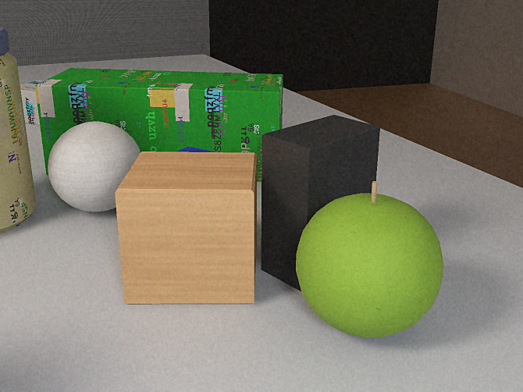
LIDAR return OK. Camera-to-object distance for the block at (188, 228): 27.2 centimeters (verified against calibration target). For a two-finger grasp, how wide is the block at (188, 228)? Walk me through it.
Distance ≈ 27.2 cm (your figure)
Opposite edges: (118, 228), (256, 228)
Span in pixels = 256 − 118 = 138 px
Focal length ≈ 570 px
Real span = distance × span in pixels / focal length = 27.2 × 138 / 570 = 6.6 cm
